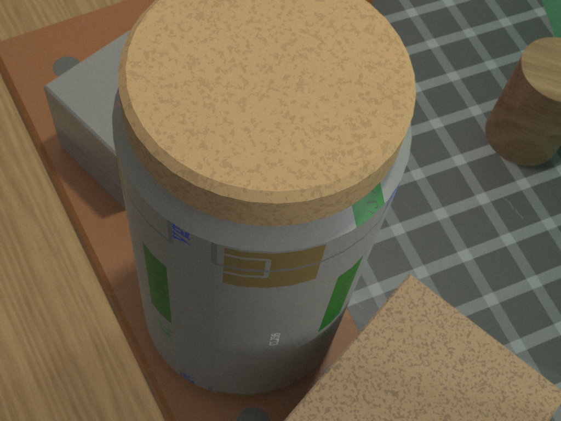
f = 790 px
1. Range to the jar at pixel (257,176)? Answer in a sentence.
I'd estimate 17.6 cm.
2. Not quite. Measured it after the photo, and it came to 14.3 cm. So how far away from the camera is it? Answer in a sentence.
The camera is 14.3 cm from the jar at pixel (257,176).
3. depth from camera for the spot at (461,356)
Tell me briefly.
Depth: 21.2 cm.
